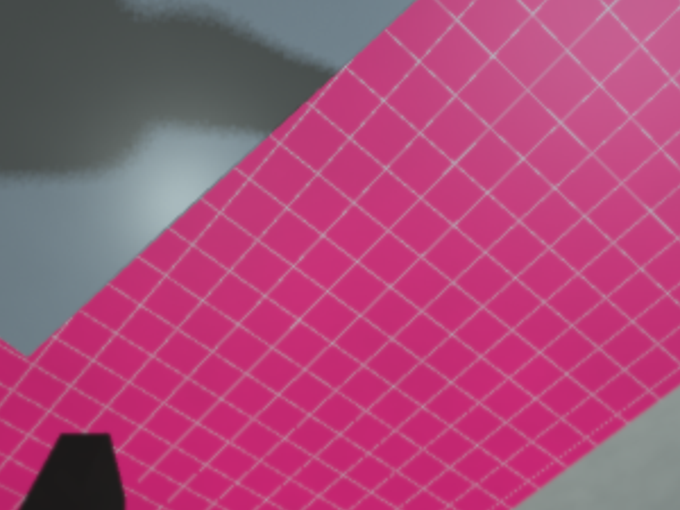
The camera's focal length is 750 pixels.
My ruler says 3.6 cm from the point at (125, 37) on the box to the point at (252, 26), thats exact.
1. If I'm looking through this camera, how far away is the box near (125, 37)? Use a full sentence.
The camera sees the box near (125, 37) at a depth of 21.5 cm.
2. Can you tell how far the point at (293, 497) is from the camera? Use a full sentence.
The distance from the camera to the point at (293, 497) is 43.5 cm.
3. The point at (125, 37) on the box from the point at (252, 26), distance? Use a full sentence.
Going straight from the point at (125, 37) on the box to the point at (252, 26) covers 3.6 cm.
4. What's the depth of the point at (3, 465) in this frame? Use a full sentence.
The depth of the point at (3, 465) is 41.6 cm.
